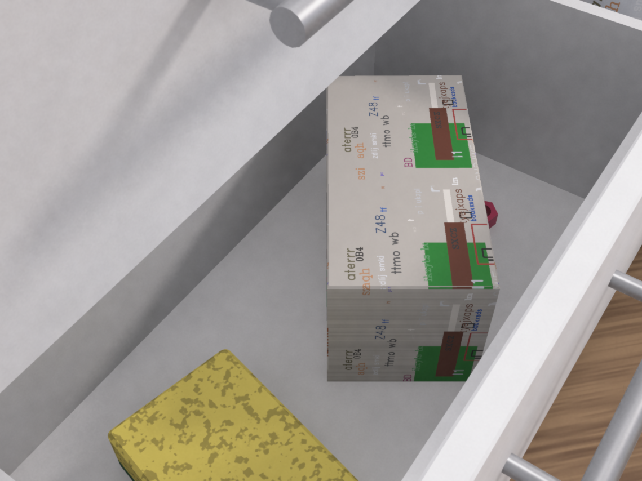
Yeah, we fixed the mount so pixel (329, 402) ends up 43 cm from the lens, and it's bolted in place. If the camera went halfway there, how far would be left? 21.5 cm
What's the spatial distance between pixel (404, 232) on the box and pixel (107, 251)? about 18.2 cm
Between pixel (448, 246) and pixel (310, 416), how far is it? about 11.8 cm
